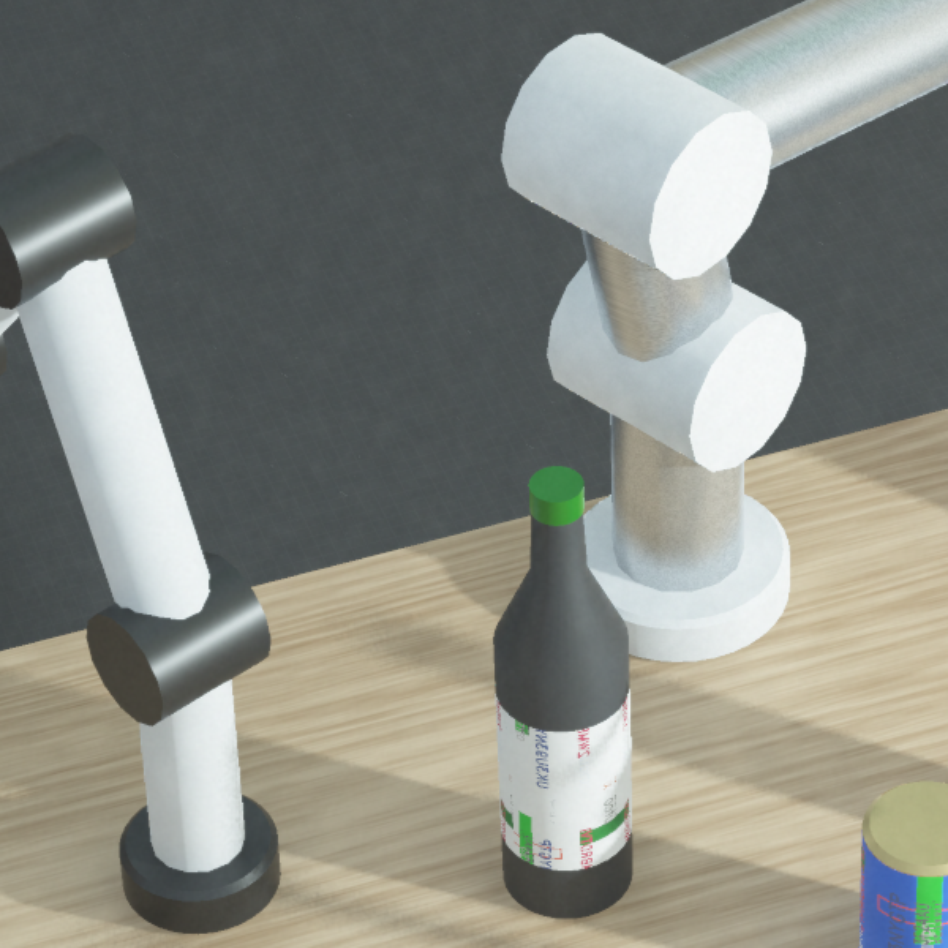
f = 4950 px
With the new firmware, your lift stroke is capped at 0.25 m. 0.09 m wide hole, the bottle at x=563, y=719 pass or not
Yes.
